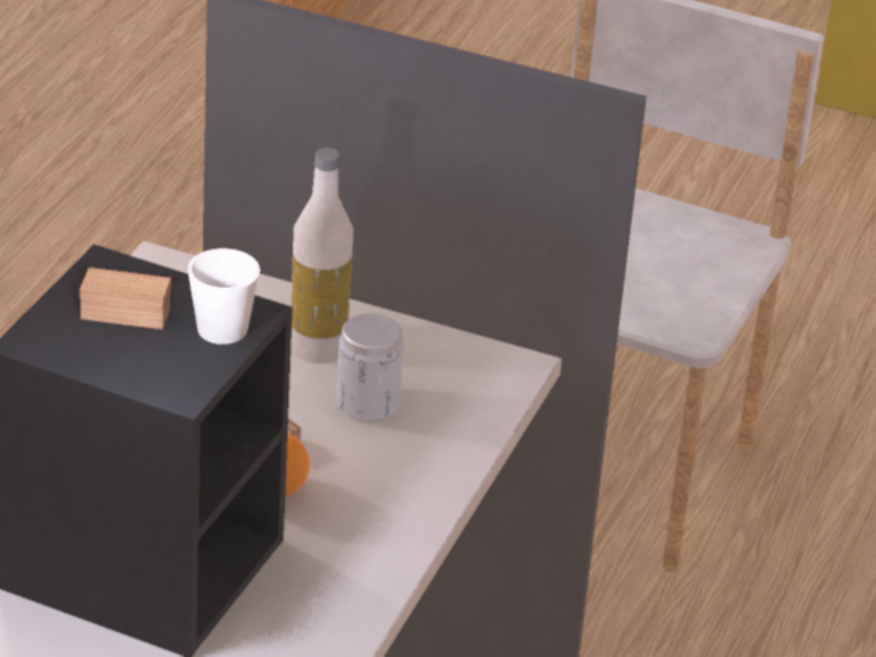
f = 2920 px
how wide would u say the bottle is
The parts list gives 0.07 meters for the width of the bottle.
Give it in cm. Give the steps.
True size = 7.0 cm (from the question)
So the width is 7.0 cm.
